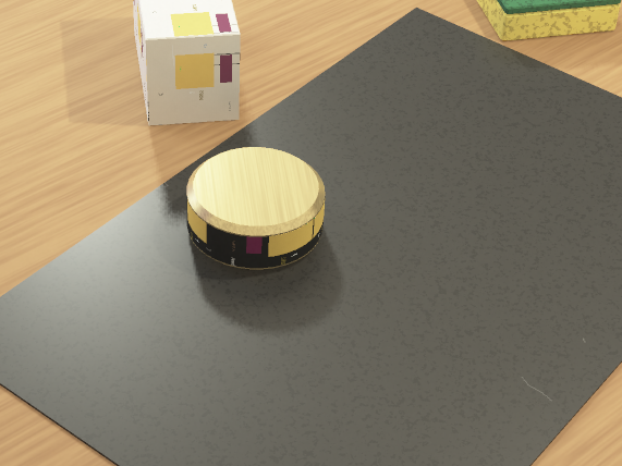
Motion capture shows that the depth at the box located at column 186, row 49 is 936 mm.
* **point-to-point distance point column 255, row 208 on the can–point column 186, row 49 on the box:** 143 mm
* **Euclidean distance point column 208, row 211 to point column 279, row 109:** 164 mm
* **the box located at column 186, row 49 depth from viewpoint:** 936 mm
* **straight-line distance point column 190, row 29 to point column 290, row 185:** 140 mm
